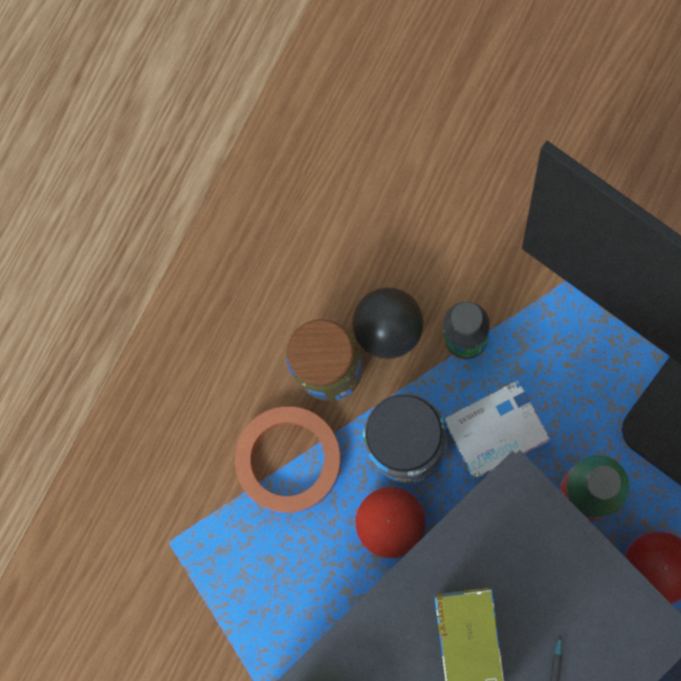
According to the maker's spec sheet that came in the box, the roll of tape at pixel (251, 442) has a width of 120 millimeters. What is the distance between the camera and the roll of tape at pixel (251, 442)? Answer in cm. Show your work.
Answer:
True span = 12.0 cm (from the question)
Opposite edges: (235, 459), (341, 459)
Span in the image = 341 − 235 = 106 px
Focal length ≈ 1520 px
Distance = focal length × true span ÷ span in the image = 1520 × 12.0 ÷ 106 = 172.1 cm
